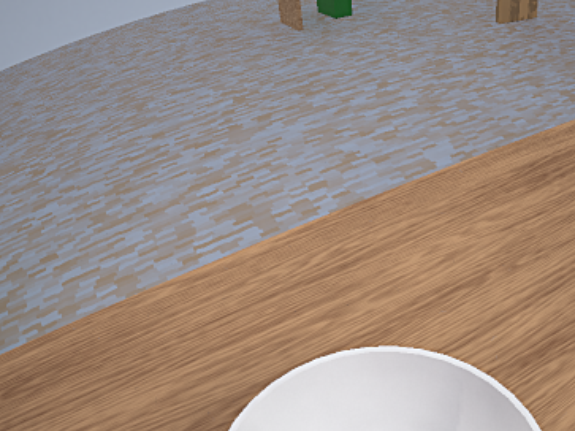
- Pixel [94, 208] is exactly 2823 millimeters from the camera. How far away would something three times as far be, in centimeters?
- 846.9 centimetres
